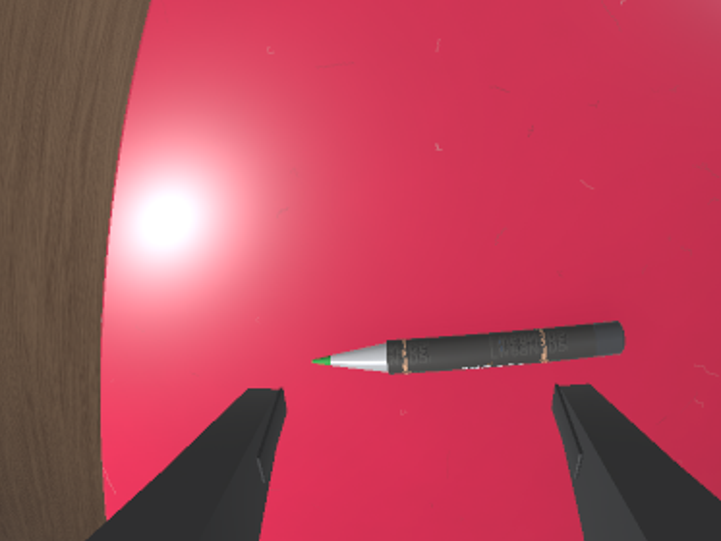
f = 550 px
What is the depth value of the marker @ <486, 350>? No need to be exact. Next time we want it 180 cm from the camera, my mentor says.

22 cm

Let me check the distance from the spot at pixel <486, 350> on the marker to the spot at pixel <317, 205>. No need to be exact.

9 cm

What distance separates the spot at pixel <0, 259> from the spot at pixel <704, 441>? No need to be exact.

146 cm

